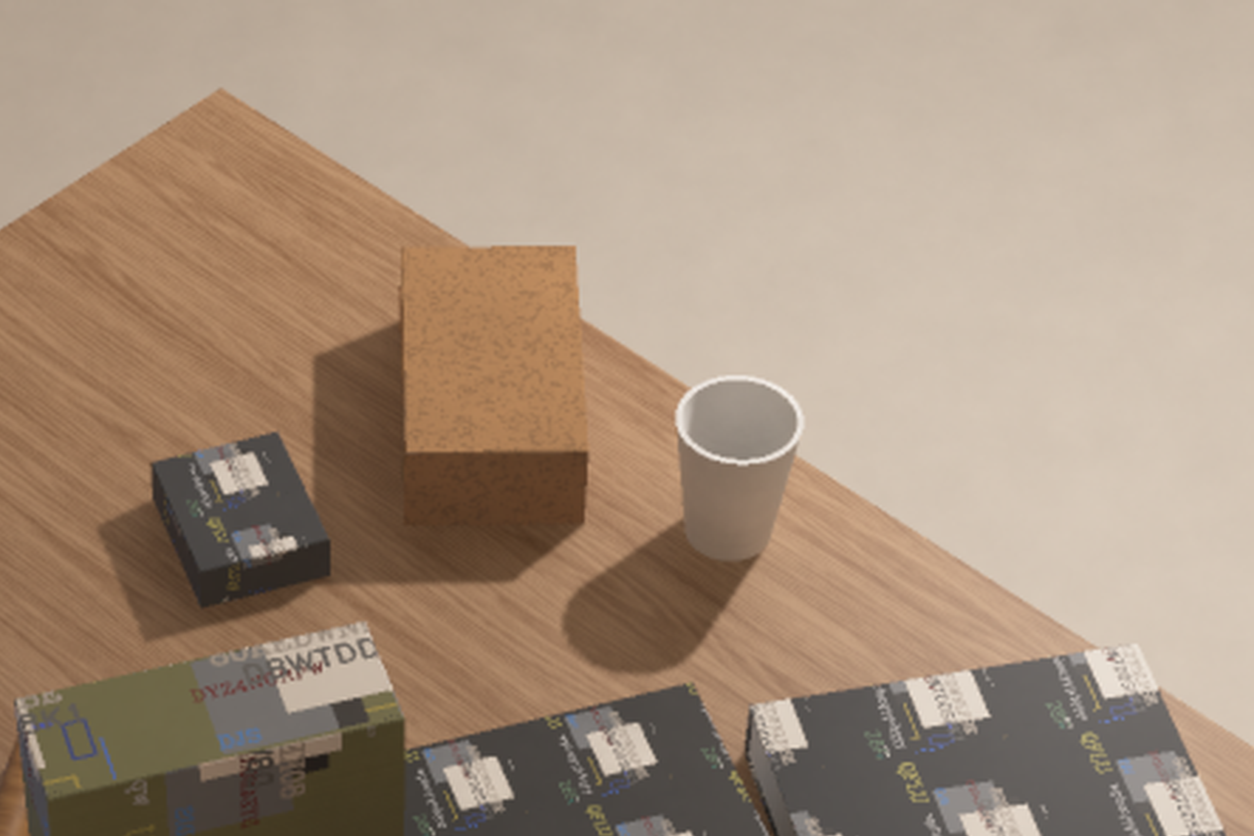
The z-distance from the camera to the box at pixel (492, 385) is 1.99 m.
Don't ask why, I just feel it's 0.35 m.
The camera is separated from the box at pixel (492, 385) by 1.99 m.
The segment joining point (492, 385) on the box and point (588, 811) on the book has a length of 0.28 m.
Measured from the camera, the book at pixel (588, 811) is 1.84 m away.
